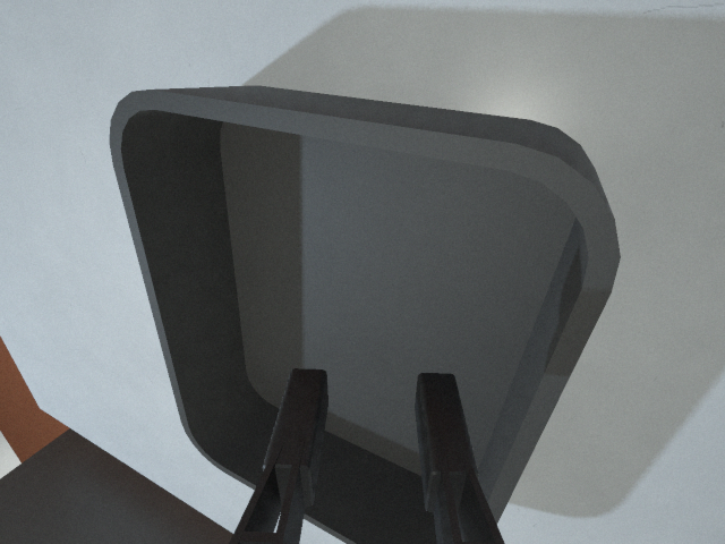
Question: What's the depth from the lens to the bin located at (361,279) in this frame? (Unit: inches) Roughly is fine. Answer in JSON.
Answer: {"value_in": 8}

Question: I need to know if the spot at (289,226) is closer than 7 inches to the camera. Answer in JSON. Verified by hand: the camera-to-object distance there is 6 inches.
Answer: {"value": true}

